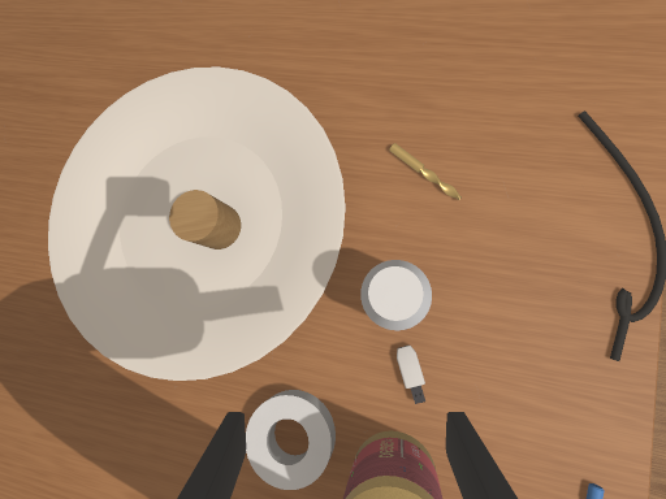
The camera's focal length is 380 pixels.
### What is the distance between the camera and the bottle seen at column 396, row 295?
The bottle seen at column 396, row 295 sits about 21 centimeters away.

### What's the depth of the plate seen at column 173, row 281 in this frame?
It's roughly 32.8 centimeters from the lens.

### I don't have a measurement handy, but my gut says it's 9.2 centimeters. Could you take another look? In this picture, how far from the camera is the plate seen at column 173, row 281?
I'd estimate 32.8 centimeters.

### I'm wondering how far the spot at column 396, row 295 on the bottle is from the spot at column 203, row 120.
24.5 centimeters

